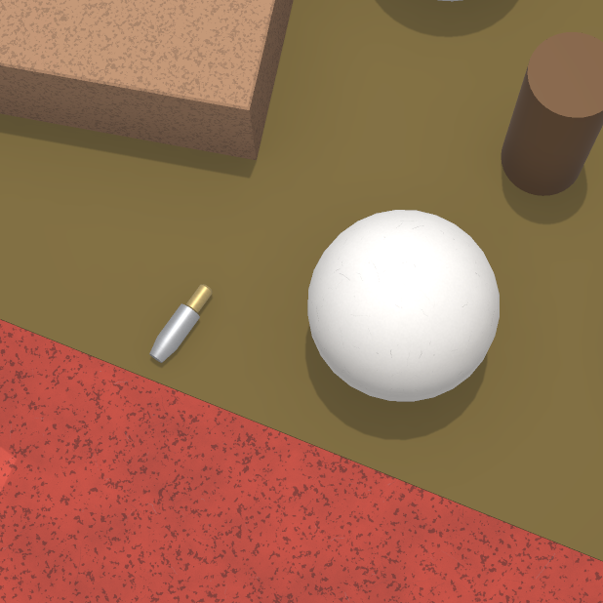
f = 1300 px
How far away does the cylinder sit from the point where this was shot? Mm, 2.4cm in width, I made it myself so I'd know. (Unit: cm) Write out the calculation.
True size = 2.4 cm (your figure)
Endpoints: (518, 94), (598, 133)
Size in the image = sqrt((598 - 518)^2 + (133 - 94)^2) = 89 px
Depth = focal length * true size / size in the image = 1300 * 2.4 / 89 = 35.1 cm
